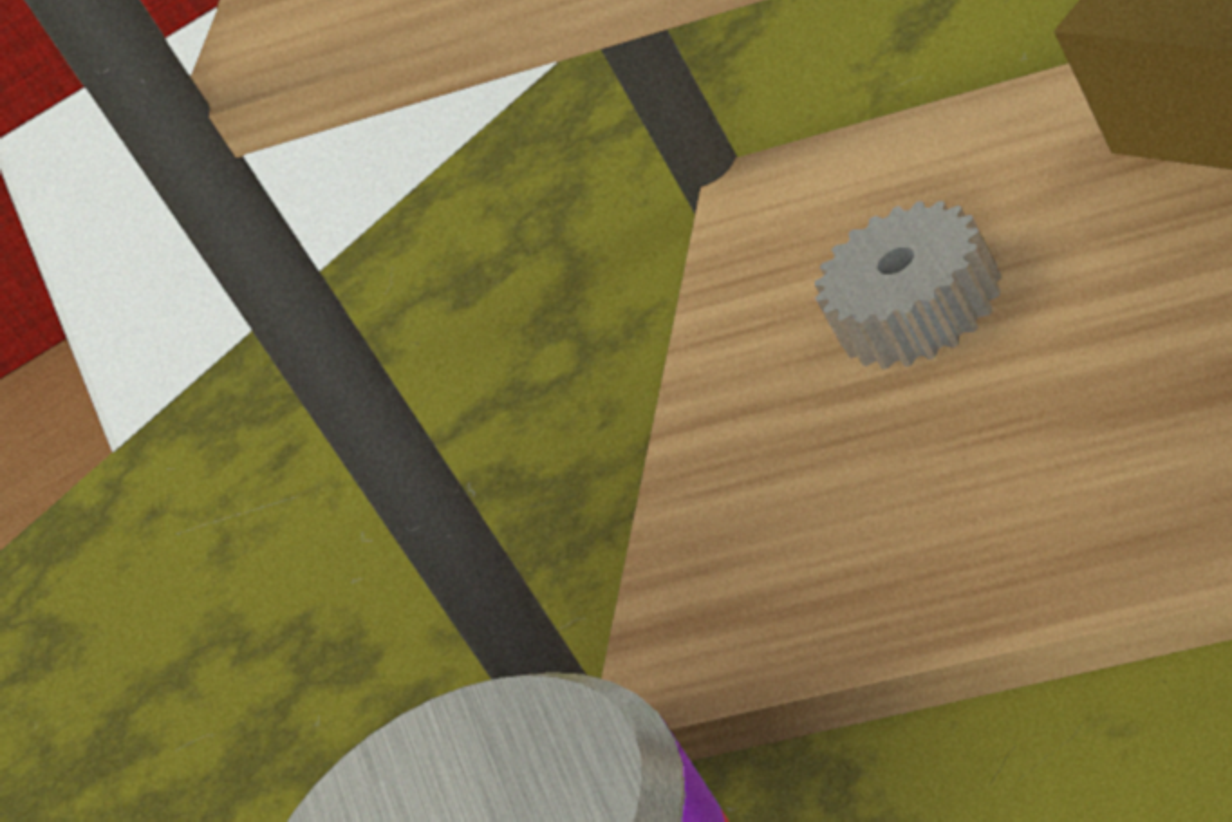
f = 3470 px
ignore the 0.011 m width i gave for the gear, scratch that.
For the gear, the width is 0.034 m.
